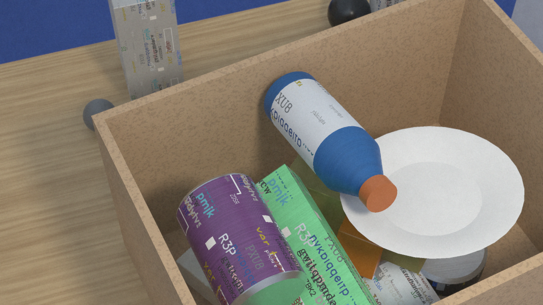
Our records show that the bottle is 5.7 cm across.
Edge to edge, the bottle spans 5.7 cm.
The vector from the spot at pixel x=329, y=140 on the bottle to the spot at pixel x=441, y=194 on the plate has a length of 11.8 cm.
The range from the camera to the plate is 81.6 cm.
